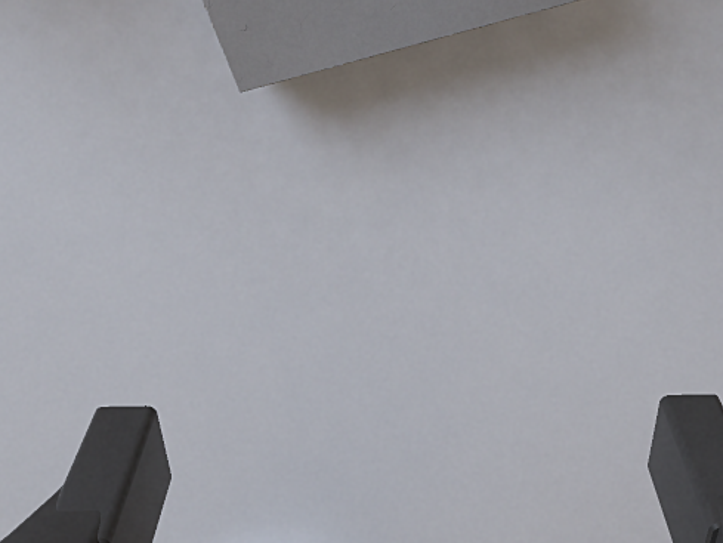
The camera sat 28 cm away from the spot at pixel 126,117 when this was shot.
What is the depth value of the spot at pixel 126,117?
28 cm.
